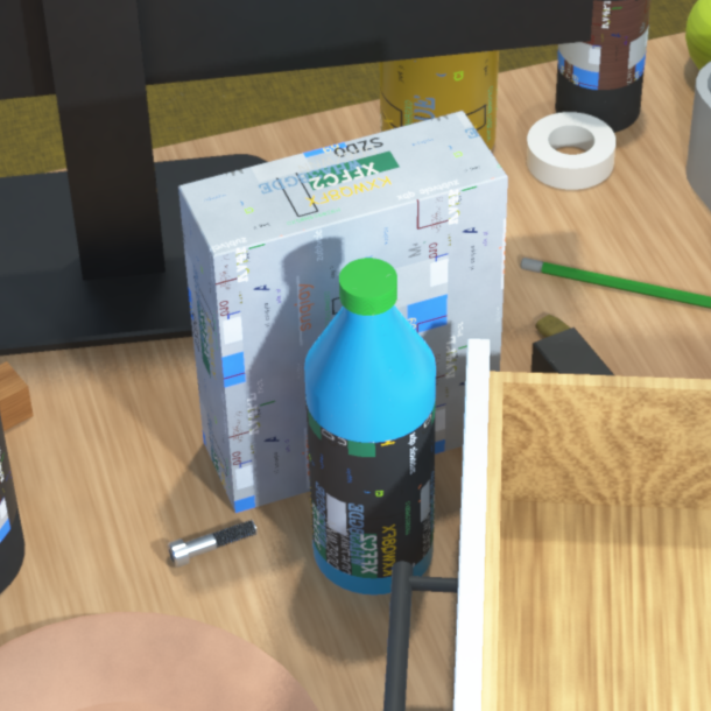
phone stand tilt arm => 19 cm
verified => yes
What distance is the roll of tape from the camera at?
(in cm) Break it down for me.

Physical size ≈ 5.9 cm
Edges: (527, 150), (614, 150)
Apparent size = 614 - 527 = 87 px
Focal length ≈ 2140 px
Depth = focal length * physical size / apparent size = 2140 * 5.9 / 87 = 145.1 cm
